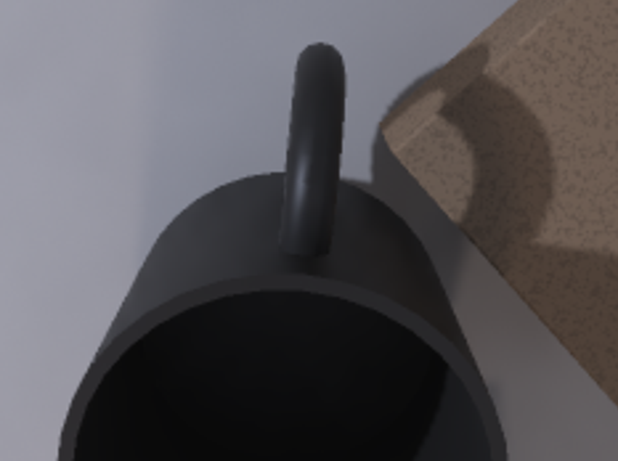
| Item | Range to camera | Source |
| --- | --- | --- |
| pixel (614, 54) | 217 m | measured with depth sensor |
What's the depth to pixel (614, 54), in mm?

About 217 millimeters, going by the photo. Is 217 m a typo?

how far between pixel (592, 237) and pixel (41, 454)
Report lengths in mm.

165 millimeters

